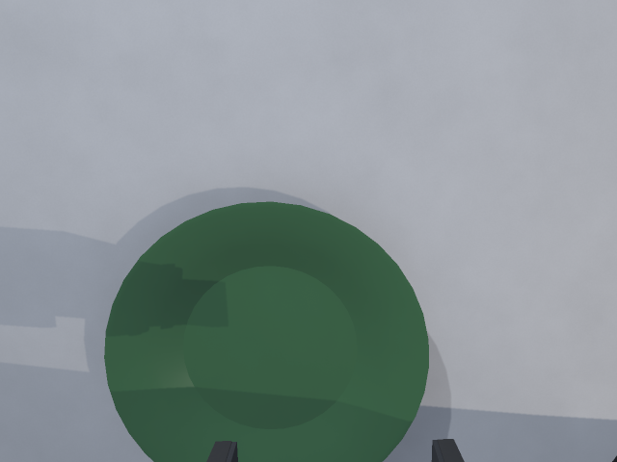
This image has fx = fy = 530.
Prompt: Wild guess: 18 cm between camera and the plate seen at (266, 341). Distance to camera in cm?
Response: About 30.5 cm.

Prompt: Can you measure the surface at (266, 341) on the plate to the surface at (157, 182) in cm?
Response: About 10.7 cm.

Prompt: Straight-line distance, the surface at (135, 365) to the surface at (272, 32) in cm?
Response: About 19.4 cm.

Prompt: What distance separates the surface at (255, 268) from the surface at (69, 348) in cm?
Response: About 11.8 cm.

